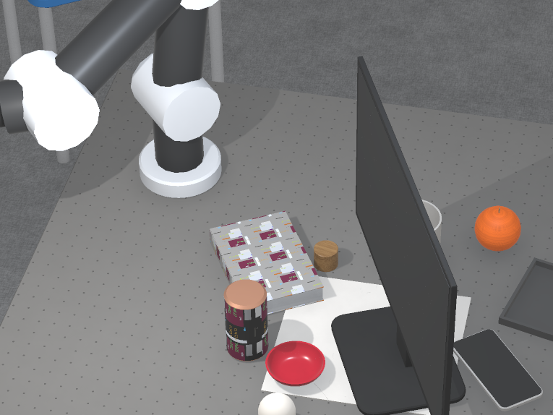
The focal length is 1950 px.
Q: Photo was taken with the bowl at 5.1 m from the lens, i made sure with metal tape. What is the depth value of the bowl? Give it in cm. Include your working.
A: Distance from the camera = 510.0 cm, as given
No estimate is needed, so the answer is 510.0 cm.
